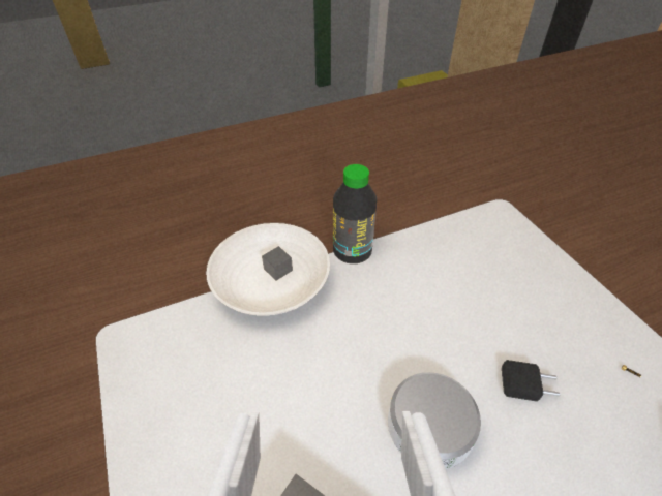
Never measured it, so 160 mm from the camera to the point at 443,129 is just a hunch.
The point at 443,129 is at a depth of 836 mm.
